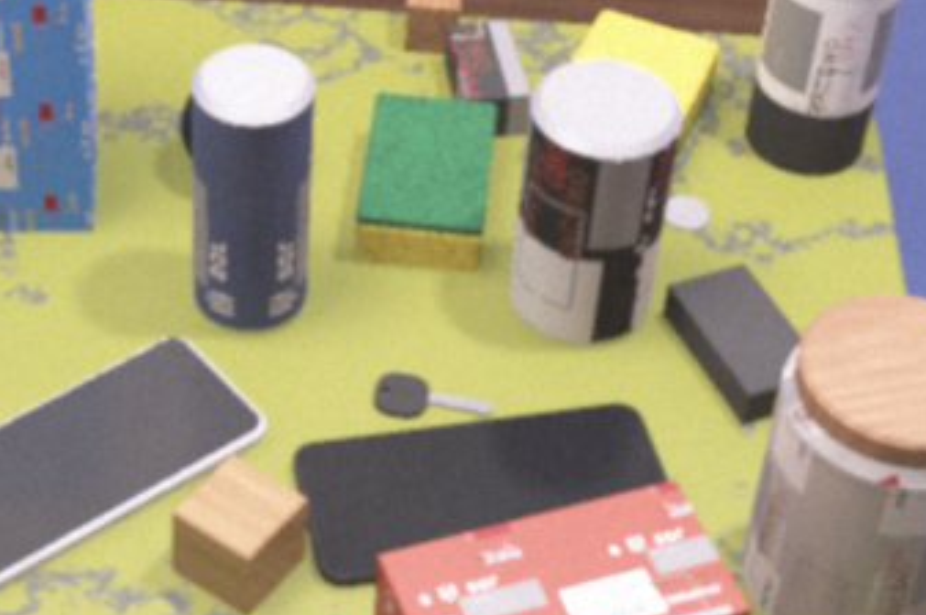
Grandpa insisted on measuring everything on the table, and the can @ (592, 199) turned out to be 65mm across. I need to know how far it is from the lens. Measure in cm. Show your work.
True span = 6.5 cm (as stated)
Opposite edges: (519, 192), (666, 210)
Apparent span = √((666 − 519)² + (210 − 192)²) = 148 px
Focal length ≈ 2290 px
Distance from the camera = focal length × true span ÷ apparent span = 2290 × 6.5 ÷ 148 = 100.6 cm
